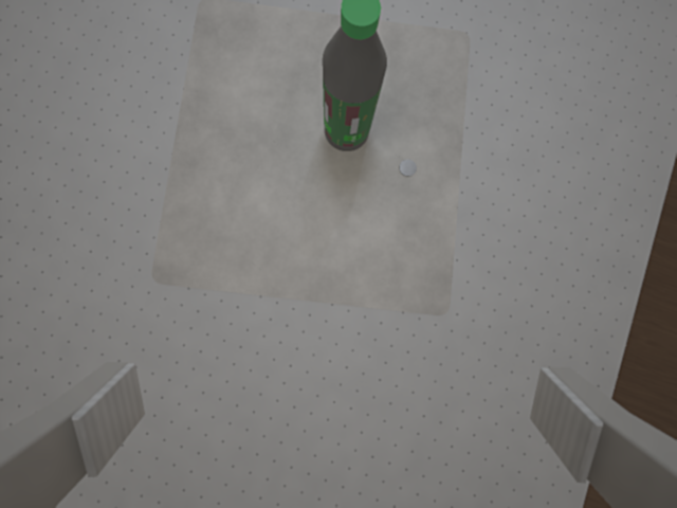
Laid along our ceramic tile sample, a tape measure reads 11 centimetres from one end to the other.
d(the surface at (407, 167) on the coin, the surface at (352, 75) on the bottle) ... 17 centimetres
